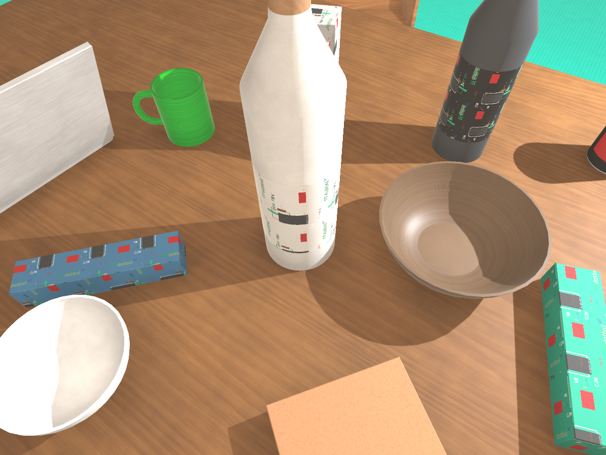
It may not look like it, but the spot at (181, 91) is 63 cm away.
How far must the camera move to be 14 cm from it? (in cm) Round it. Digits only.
49
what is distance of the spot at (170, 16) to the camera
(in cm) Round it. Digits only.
86
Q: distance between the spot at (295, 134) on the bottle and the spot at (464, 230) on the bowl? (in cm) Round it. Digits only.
30
